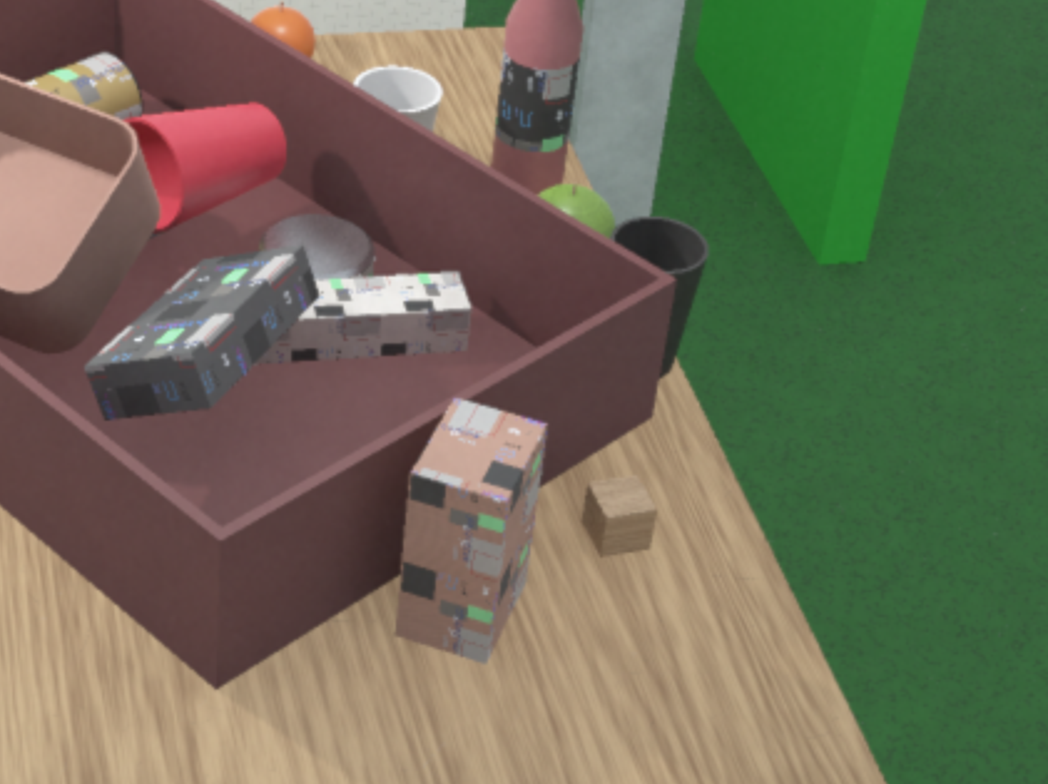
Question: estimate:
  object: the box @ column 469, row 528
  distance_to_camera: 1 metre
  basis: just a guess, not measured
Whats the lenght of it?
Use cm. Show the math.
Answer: Distance: about 135.5 cm
Edges: (450, 650), (485, 406)
Size in the image = sqrt((485 - 450)^2 + (650 - 406)^2) = 246 px
Focal length: about 2240 px
Physical size = distance * size in the image / focal length = 135.5 * 246 / 2240 = 14.9 cm
